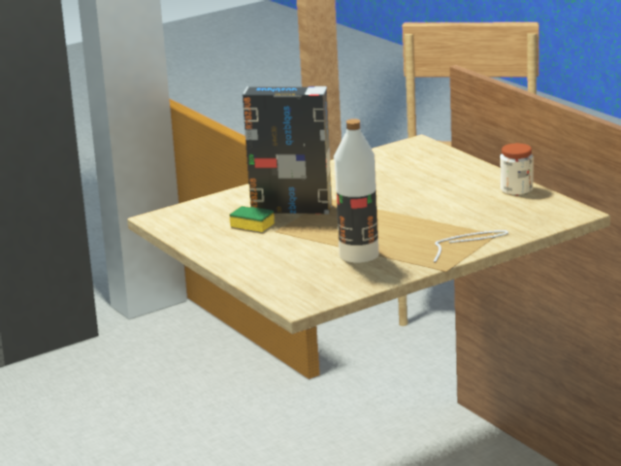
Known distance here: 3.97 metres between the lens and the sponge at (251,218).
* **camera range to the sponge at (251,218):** 3.97 metres
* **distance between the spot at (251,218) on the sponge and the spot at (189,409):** 1.14 metres
